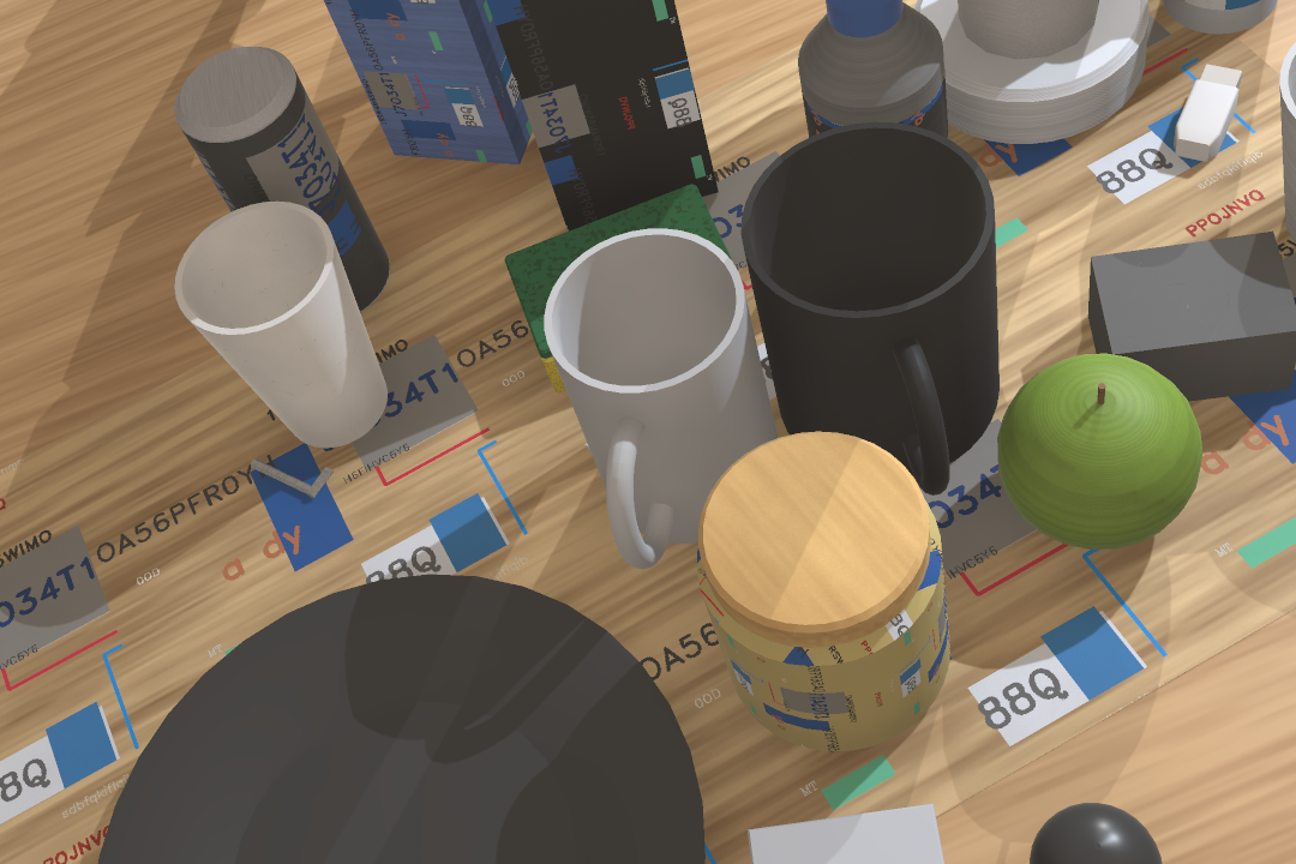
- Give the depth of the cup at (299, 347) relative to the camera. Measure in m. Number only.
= 0.687
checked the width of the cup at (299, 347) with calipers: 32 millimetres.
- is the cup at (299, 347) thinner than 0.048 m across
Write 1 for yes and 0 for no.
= 1
